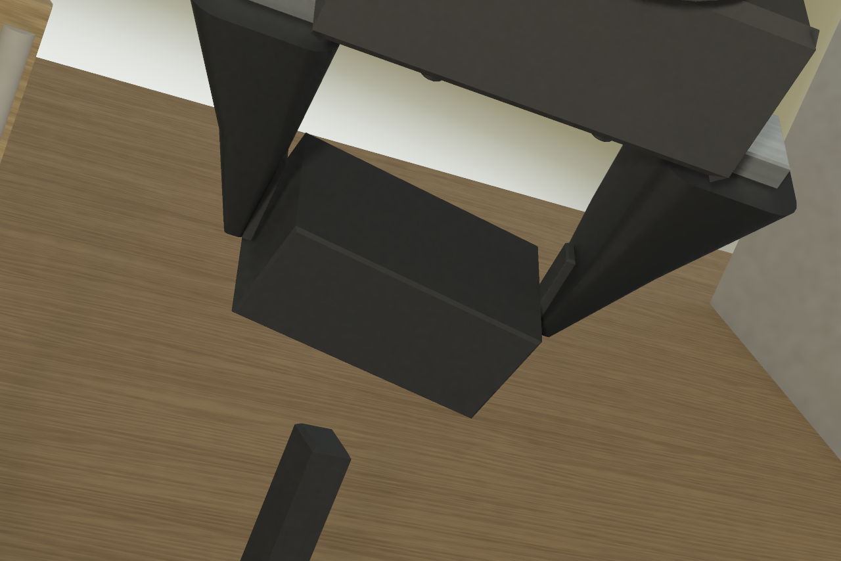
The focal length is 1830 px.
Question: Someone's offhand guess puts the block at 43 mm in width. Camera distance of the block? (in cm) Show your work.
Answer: Physical size ≈ 4.0 cm
Edge pixels: (354, 365), (437, 197)
Size in the image = √((437 − 354)² + (365 − 197)²) = 187 px
Depth = focal length × physical size / size in the image = 1830 × 4.0 / 187 = 39.1 cm
